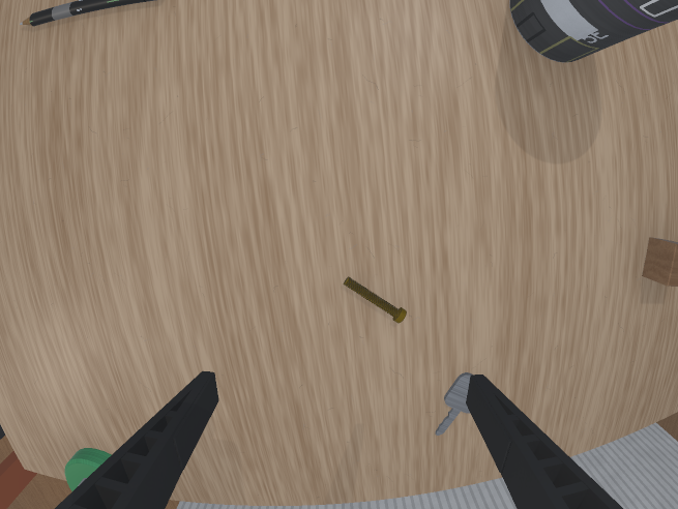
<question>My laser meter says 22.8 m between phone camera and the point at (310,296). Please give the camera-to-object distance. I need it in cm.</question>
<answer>I think there's been a mix-up: it looks like 22.8 centimeters, not 22.8 m.</answer>
